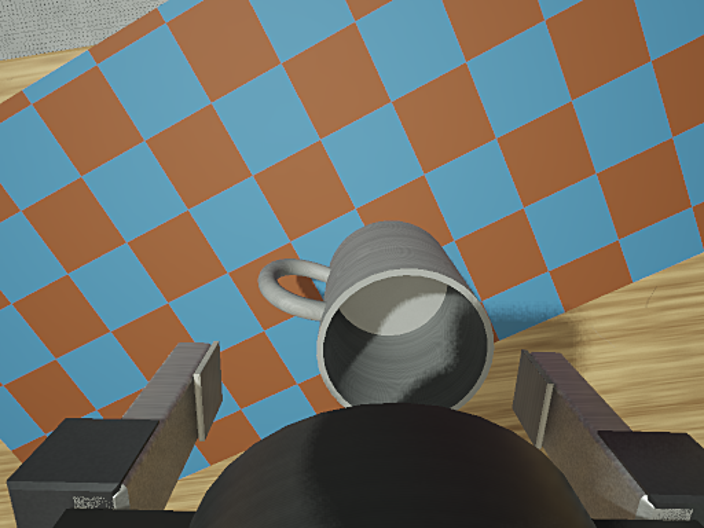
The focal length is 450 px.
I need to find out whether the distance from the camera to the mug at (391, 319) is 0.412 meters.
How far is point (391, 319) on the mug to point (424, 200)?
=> 0.082 meters
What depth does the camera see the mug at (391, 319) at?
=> 0.304 meters
